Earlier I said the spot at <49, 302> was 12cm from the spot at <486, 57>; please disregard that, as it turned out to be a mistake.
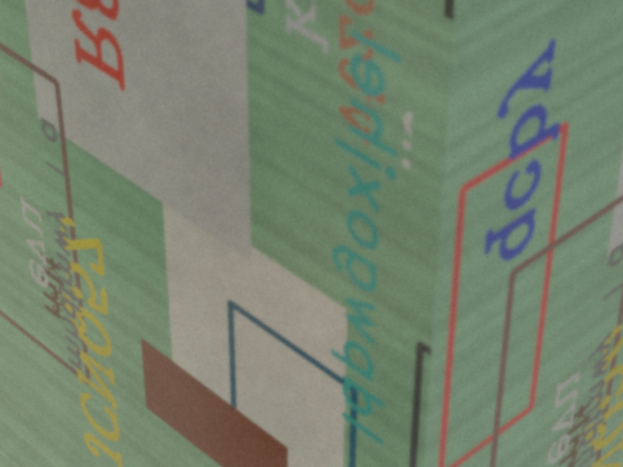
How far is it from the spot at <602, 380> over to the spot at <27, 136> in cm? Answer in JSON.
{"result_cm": 9}
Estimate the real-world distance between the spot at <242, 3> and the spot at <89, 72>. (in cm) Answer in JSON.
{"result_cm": 4}
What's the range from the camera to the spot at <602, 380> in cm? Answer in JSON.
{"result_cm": 22}
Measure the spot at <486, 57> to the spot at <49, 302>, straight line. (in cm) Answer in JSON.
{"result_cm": 11}
